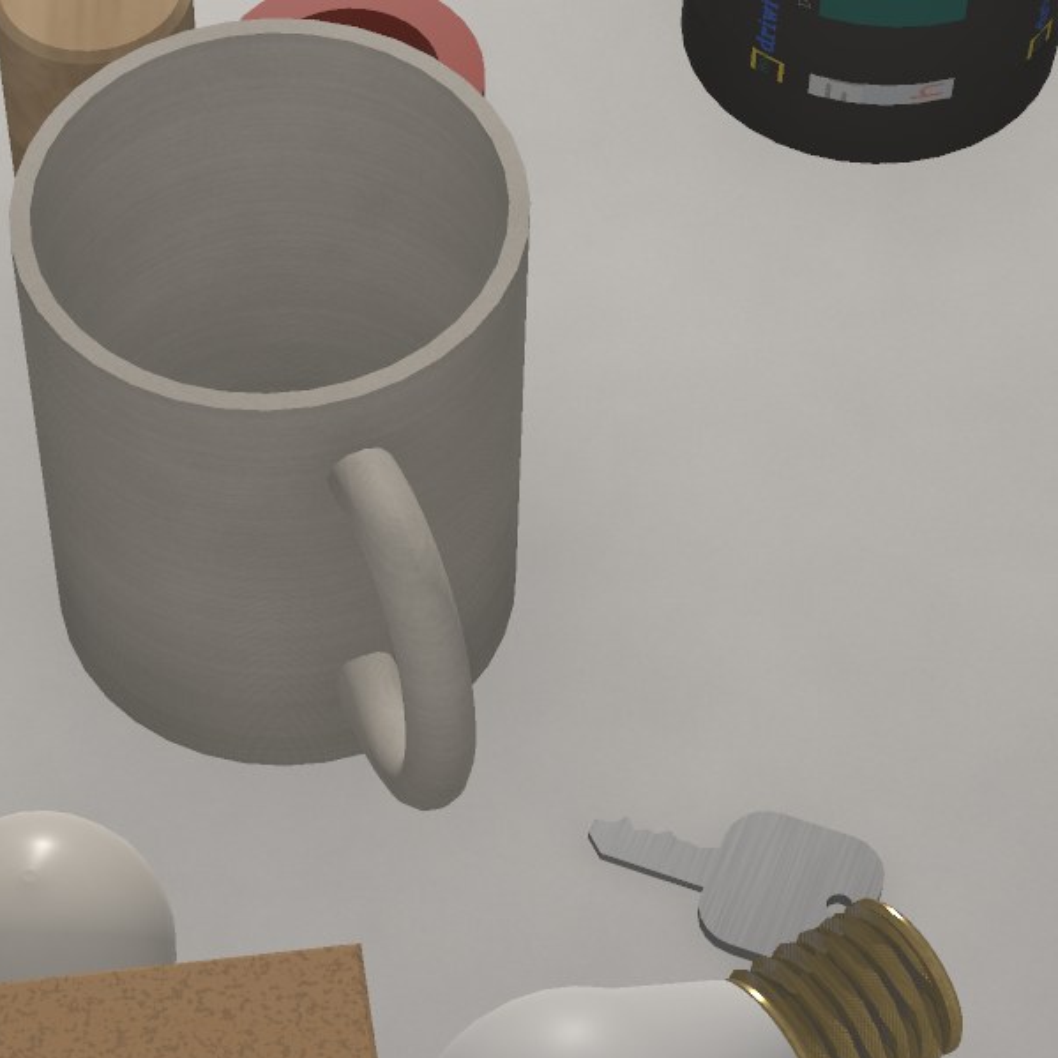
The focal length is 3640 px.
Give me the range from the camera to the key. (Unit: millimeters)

I'd say 556 mm.

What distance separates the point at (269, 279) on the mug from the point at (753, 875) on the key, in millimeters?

124 mm or so.

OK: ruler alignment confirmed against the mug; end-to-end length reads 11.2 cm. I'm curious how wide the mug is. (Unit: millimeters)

70 mm

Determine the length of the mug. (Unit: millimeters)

Using the given value, 112 mm.

